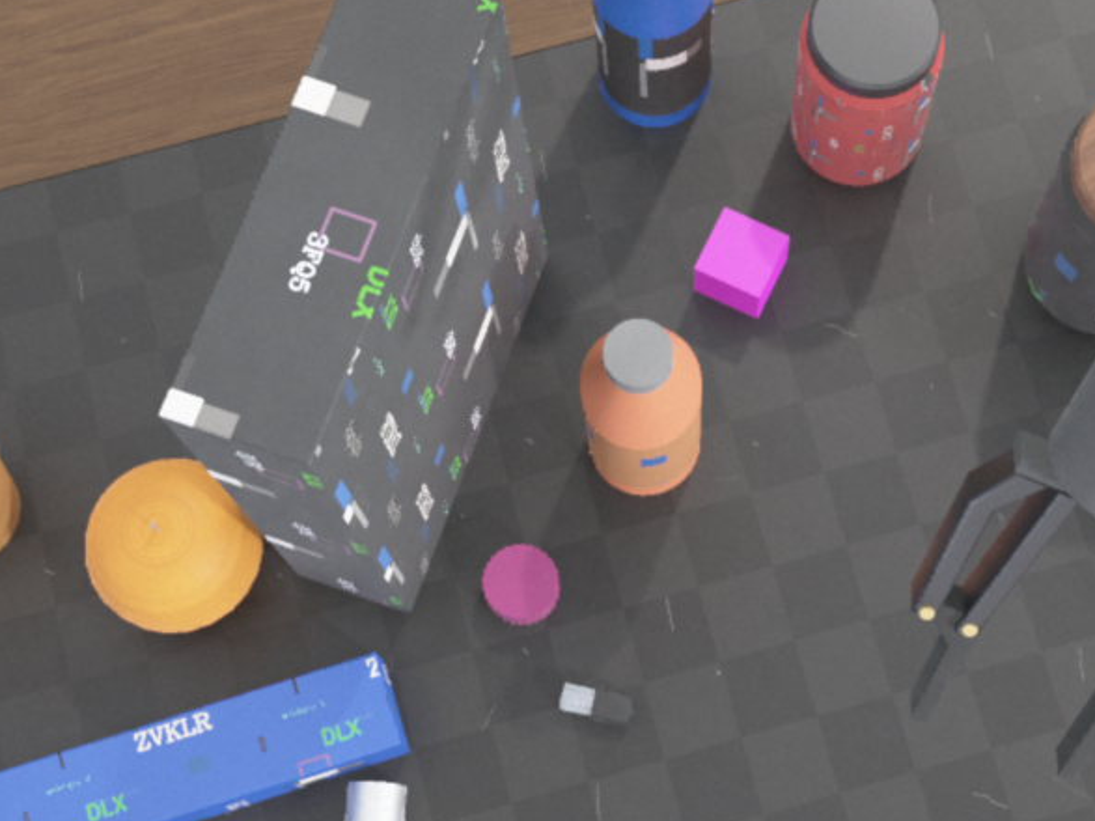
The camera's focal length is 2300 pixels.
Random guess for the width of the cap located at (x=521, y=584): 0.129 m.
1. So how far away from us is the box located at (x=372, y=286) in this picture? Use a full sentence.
Relative to the camera, the box located at (x=372, y=286) sits at a depth of 0.828 m.
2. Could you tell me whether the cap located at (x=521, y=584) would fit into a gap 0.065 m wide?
yes
